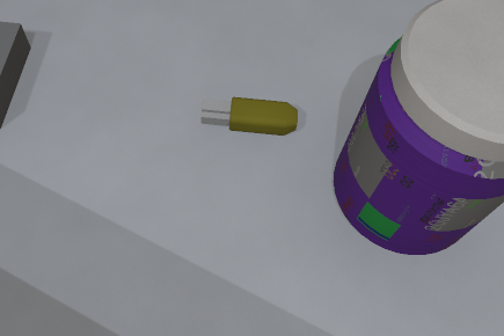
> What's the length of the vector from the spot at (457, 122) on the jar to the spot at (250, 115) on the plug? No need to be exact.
Just about 5 in.
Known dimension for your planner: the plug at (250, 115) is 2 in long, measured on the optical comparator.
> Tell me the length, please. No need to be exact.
2 in.
